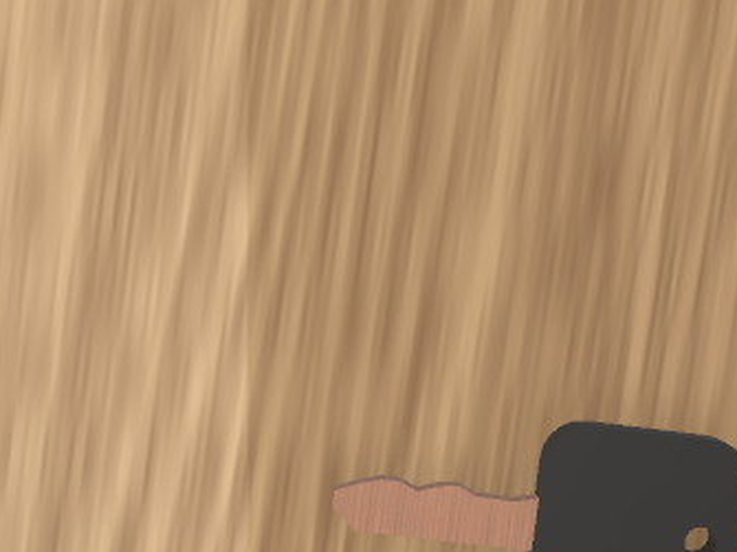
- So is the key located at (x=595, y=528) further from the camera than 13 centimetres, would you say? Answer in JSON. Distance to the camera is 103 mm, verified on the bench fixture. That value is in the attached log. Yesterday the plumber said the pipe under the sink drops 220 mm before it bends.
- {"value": false}
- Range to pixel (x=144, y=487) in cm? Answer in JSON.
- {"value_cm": 10.5}
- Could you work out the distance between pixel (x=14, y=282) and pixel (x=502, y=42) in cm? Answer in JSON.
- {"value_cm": 4.9}
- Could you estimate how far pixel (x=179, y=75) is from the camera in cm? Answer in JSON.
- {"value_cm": 10.3}
